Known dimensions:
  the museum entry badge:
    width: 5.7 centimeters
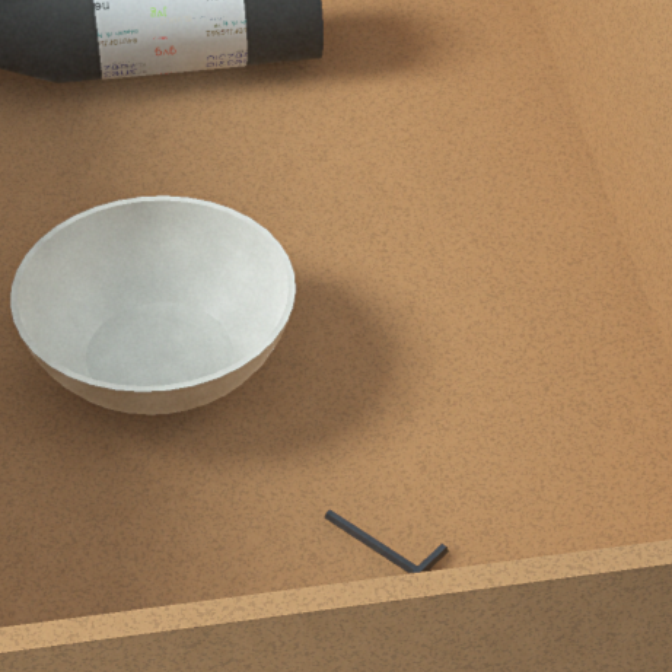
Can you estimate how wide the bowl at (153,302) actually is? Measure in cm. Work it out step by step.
Distance ≈ 91.3 cm
Edges: (10, 305), (292, 305)
Span in pixels = 292 - 10 = 282 px
Focal length ≈ 2060 px
Actual span = distance × span in pixels / focal length = 91.3 × 282 / 2060 = 12.5 cm
